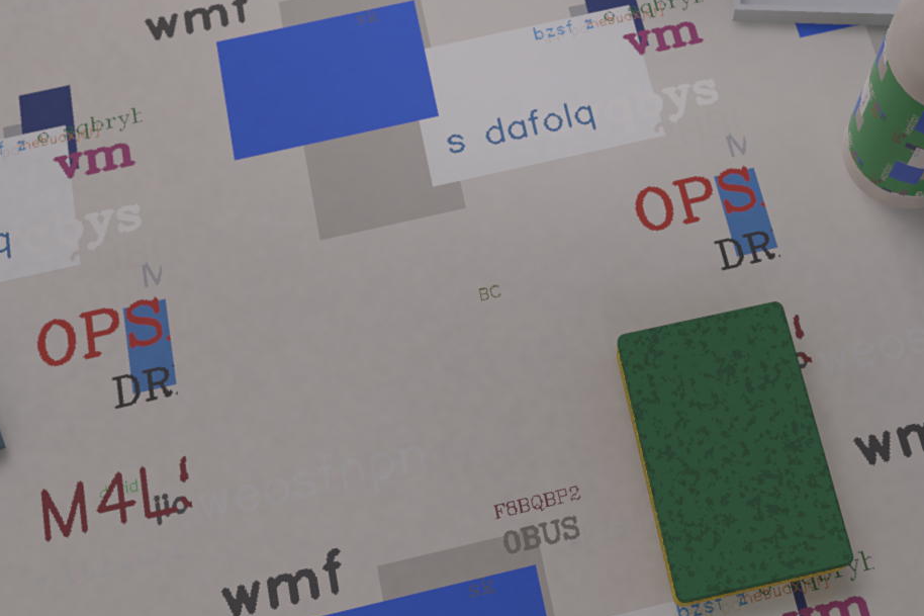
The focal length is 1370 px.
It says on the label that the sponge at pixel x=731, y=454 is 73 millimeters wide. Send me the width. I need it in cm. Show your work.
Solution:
True size ≈ 7.3 cm (your figure)
There's nothing to calculate: the width is 7.3 cm.
